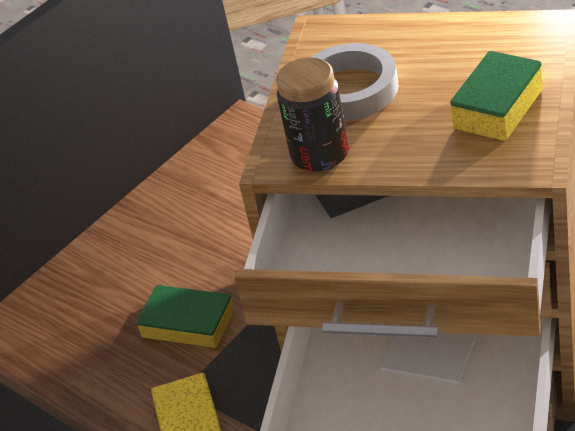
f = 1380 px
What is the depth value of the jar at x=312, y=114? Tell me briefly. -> Estimated at 4.4 ft.
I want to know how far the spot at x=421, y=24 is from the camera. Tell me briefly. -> About 5.1 ft.
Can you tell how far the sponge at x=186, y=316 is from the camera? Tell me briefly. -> That's 5.7 ft.
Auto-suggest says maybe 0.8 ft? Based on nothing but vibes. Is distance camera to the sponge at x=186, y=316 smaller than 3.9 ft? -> No.
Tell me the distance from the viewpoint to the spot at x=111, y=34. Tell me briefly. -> Roughly 6 ft.
